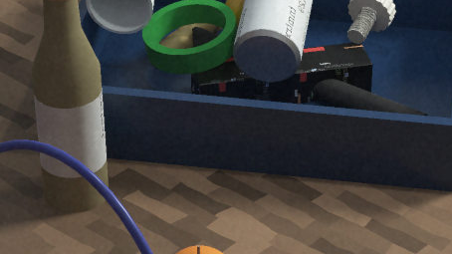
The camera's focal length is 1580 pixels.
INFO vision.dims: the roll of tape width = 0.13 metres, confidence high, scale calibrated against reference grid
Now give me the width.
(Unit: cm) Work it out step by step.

Real size = 13.0 cm (as stated)
No estimate is needed, so the answer is 13.0 cm.
